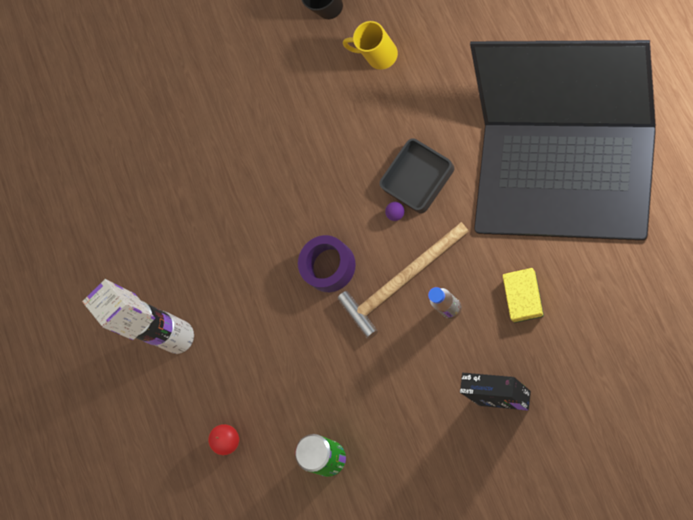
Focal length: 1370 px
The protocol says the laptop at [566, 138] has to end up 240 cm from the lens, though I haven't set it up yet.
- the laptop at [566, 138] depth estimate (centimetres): 281
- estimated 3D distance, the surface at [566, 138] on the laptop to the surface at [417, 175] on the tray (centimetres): 32
